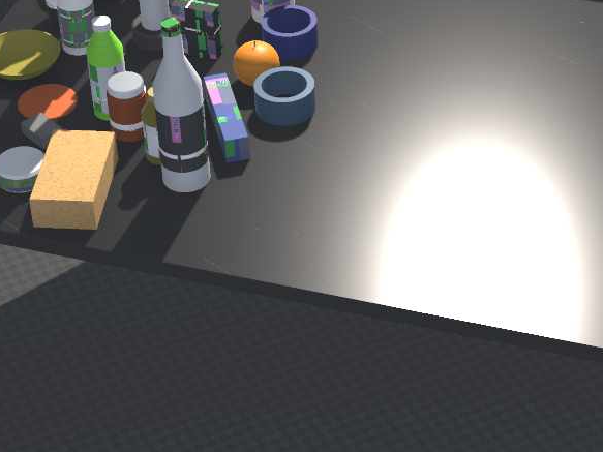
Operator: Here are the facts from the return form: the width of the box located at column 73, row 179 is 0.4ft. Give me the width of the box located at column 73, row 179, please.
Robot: From what you told me, 0.4ft.
